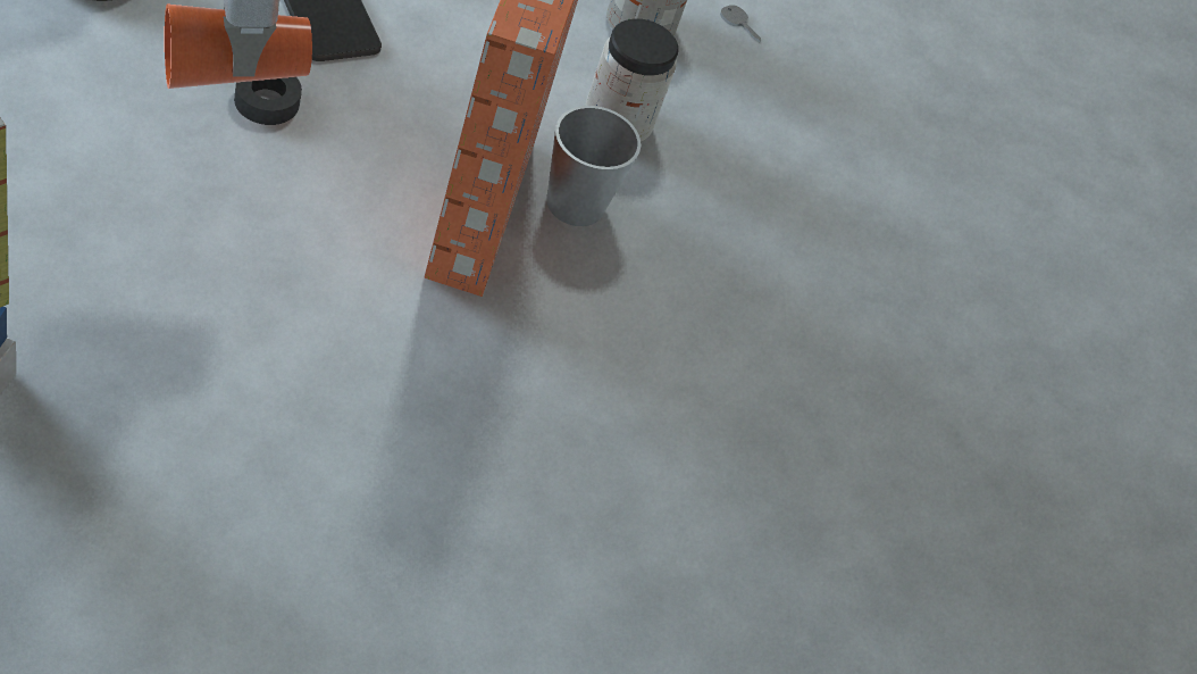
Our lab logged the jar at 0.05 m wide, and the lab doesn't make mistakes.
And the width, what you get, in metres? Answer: The answer is 0.05 m.
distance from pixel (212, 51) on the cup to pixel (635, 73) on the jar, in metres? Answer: 0.32 m
